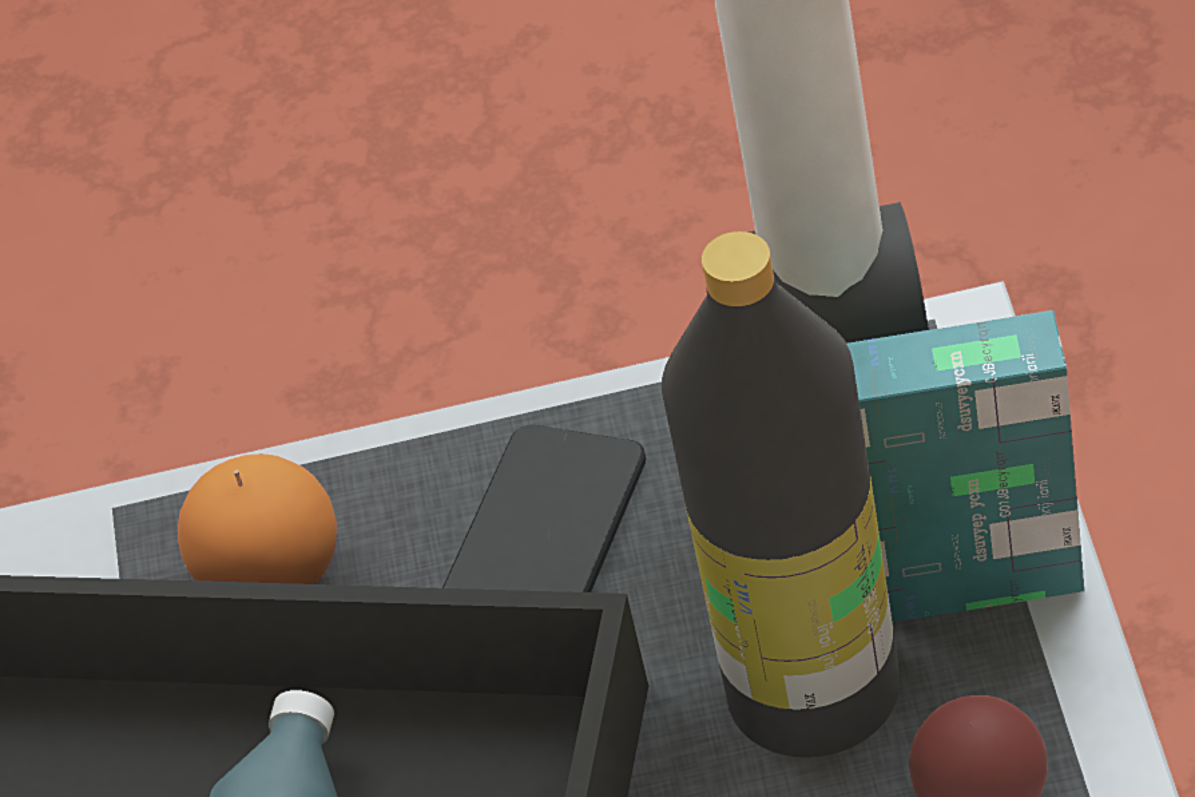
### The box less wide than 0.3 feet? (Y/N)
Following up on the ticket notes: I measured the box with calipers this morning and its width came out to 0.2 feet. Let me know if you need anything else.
Y

